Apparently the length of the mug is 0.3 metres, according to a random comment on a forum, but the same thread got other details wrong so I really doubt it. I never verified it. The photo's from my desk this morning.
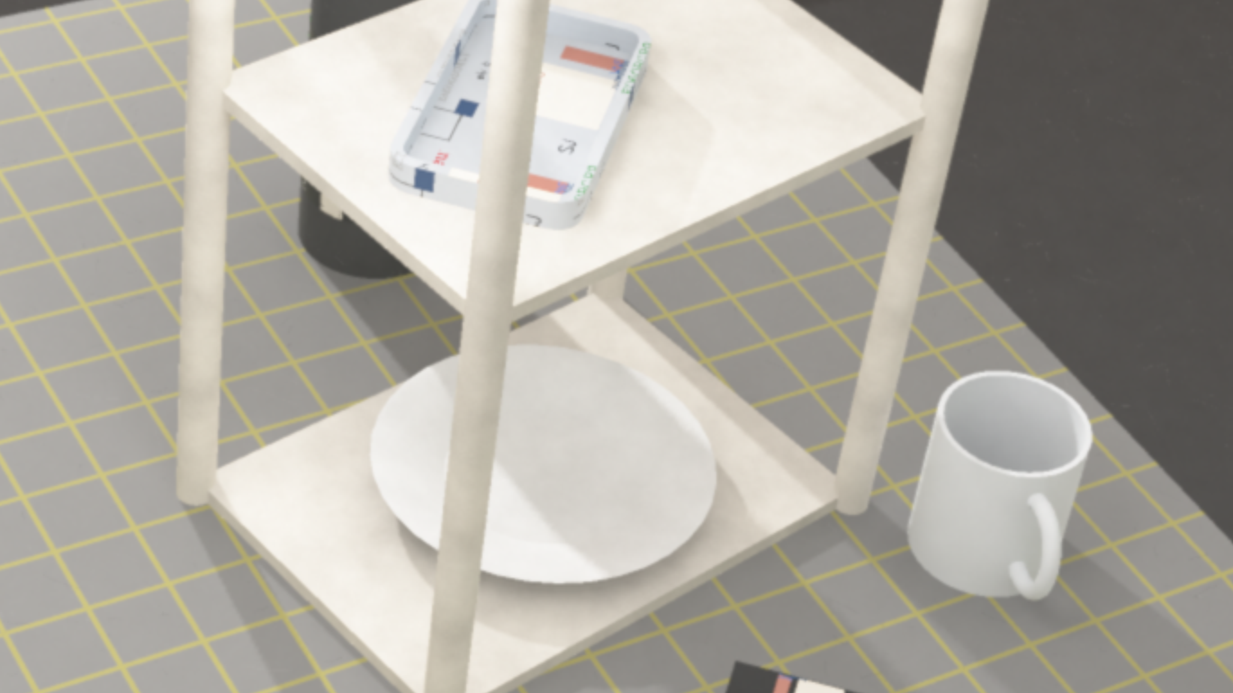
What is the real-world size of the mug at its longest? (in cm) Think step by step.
Distance from the camera ≈ 163.5 cm
Endpoints: (971, 593), (1027, 375)
Apparent span = √((1027 - 971)² + (593 - 375)²) = 225 px
Focal length ≈ 2970 px
Physical span = distance from the camera × apparent span / focal length = 163.5 × 225 / 2970 = 12.4 cm
